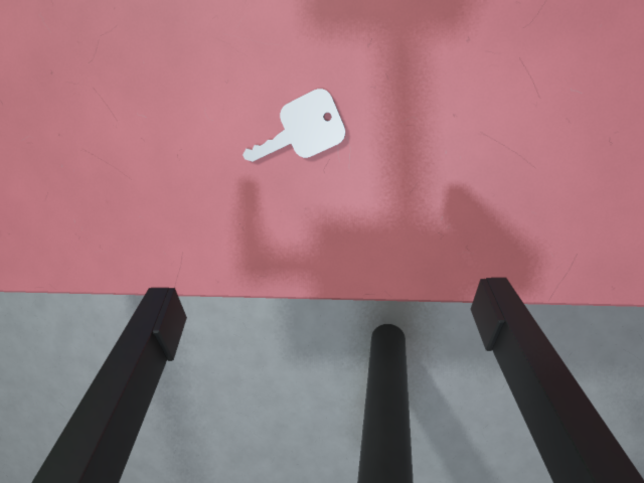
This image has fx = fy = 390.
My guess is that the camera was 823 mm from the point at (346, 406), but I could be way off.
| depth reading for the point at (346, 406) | 1139 mm |
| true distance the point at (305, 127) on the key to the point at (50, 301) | 1327 mm |
